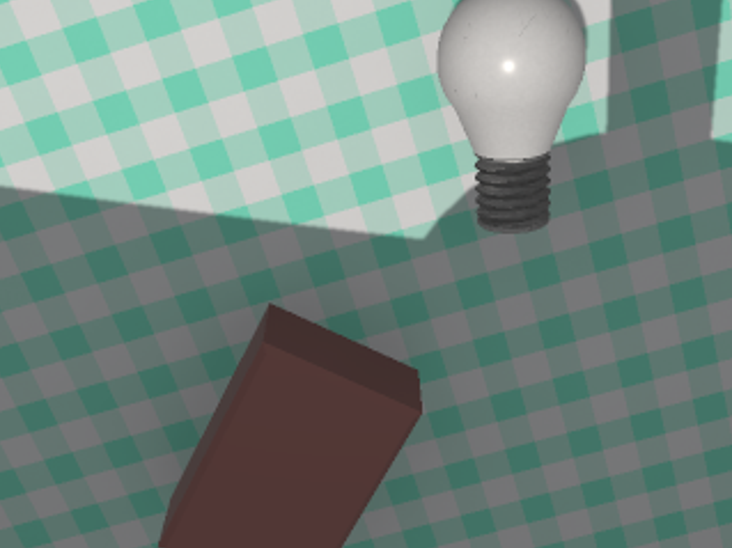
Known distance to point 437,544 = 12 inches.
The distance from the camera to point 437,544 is 12 inches.
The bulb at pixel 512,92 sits 9 inches from the camera.
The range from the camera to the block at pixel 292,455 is 10.4 inches.
